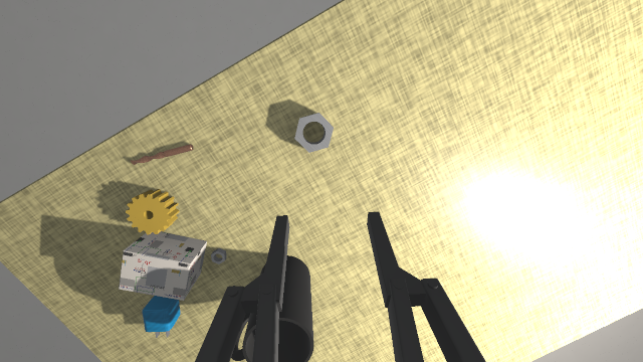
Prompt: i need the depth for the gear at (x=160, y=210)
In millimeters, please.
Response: about 297 millimeters

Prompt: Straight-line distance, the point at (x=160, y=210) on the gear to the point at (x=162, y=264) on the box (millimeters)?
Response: about 59 millimeters

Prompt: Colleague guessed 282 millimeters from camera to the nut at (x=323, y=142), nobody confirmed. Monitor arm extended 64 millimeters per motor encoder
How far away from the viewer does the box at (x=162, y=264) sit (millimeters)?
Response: about 279 millimeters

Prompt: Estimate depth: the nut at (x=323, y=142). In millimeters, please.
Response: about 293 millimeters

